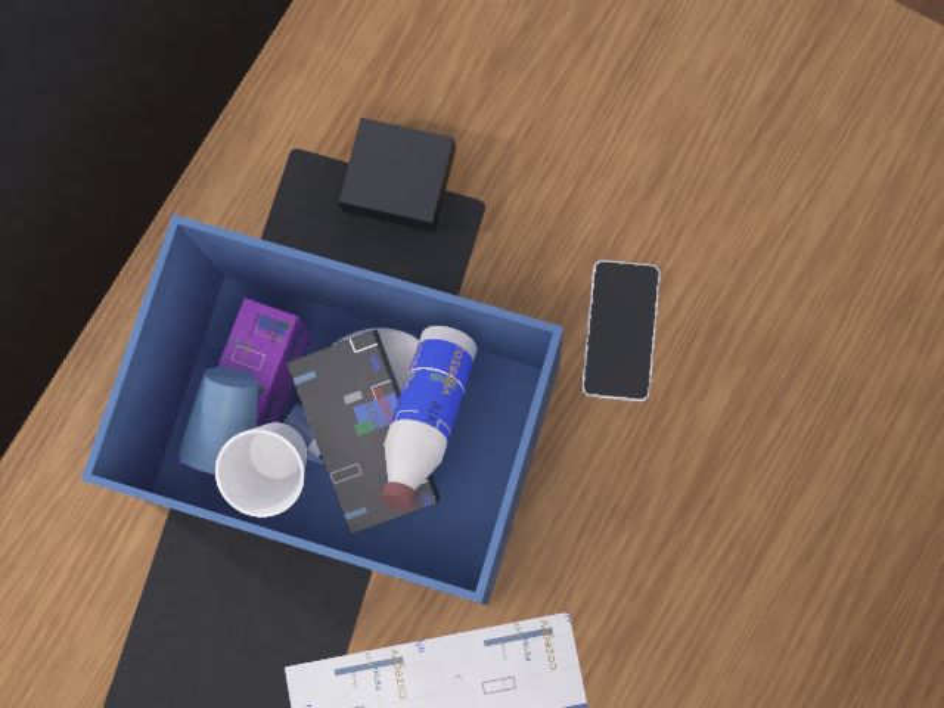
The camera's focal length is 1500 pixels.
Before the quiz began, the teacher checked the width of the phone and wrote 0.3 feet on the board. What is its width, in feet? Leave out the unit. 0.3
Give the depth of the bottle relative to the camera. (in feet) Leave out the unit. 5.9
